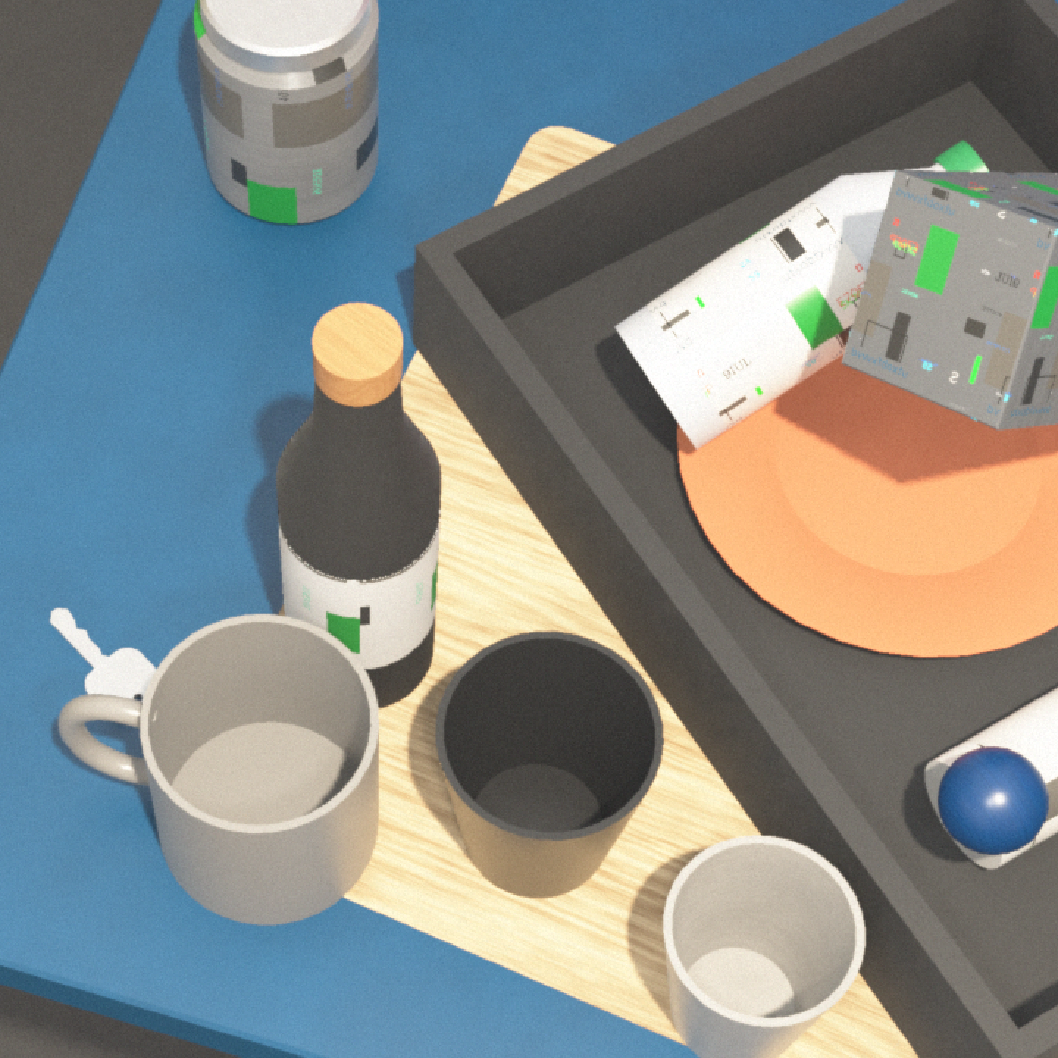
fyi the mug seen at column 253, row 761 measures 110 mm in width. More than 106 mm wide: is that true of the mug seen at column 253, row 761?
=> yes
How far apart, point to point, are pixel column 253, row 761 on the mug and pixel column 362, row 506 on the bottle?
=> about 182 mm
